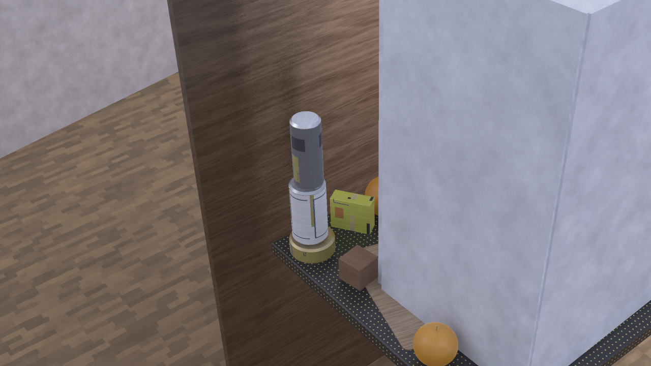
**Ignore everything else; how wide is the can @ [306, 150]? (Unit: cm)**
5

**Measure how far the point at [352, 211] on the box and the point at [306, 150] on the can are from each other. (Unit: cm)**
22

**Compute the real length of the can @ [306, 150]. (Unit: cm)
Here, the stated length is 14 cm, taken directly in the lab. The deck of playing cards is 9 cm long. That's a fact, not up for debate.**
14

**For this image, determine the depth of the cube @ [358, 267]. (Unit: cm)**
142

